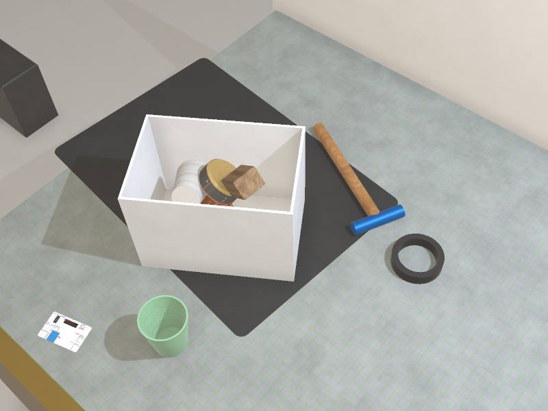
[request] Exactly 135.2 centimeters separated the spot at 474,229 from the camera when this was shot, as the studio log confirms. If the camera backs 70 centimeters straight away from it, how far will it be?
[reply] 205.2 centimeters.
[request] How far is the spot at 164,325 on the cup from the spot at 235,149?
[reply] 35.7 centimeters.
